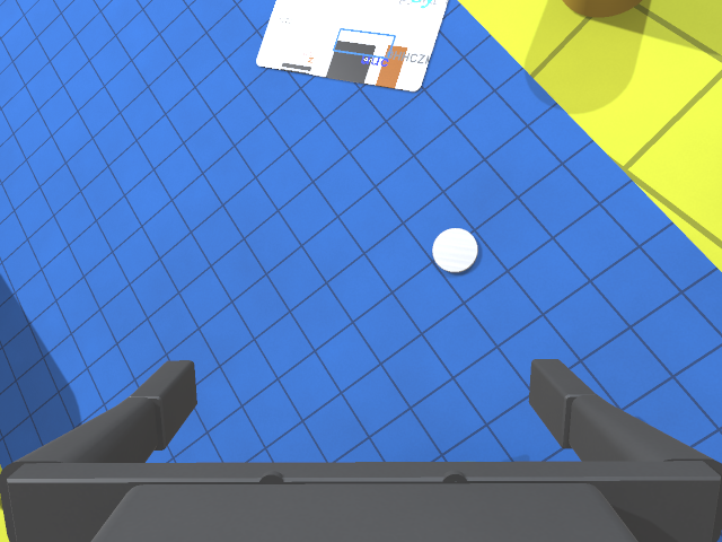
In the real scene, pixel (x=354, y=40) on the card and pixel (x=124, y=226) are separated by 148 millimetres, point to point.
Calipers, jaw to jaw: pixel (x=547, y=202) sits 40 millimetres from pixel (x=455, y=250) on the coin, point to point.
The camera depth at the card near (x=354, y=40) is 225 millimetres.
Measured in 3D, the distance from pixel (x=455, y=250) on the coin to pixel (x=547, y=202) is 40 millimetres.
